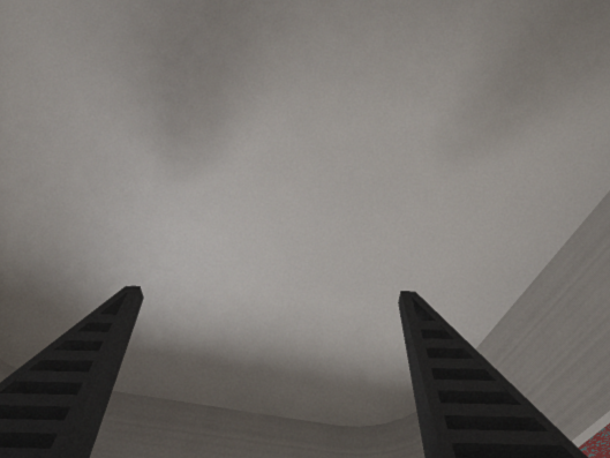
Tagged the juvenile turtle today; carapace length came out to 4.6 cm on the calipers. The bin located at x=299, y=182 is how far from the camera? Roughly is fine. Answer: I'd estimate 15 cm.
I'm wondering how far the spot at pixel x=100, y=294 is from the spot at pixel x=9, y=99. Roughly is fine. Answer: About 8 cm apart.
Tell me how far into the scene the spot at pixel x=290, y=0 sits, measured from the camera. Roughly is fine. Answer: Roughly 11 cm from the viewpoint.
